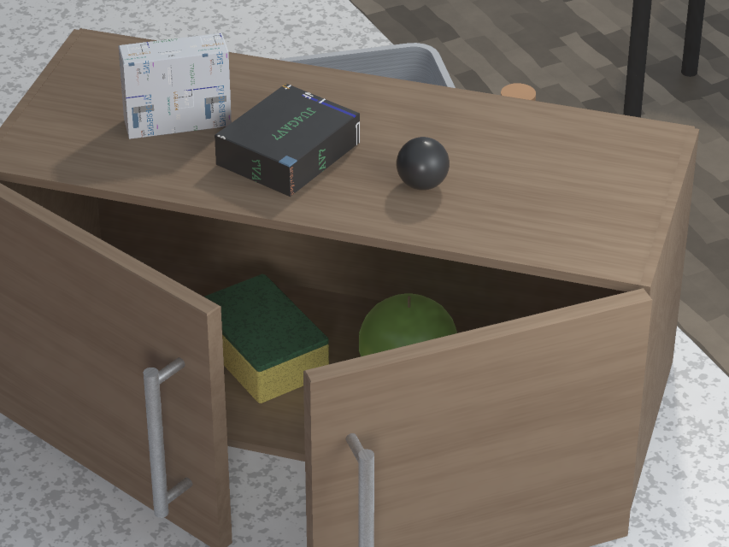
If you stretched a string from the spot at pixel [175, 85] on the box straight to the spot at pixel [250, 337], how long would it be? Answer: 0.24 m
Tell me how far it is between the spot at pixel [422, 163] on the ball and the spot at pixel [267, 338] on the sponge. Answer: 0.26 m
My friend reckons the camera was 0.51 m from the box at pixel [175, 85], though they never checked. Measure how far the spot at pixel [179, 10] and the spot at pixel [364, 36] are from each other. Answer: 0.2 m
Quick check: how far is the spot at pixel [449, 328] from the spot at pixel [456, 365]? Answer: 0.27 m
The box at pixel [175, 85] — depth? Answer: 1.69 m
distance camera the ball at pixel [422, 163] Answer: 1.64 m
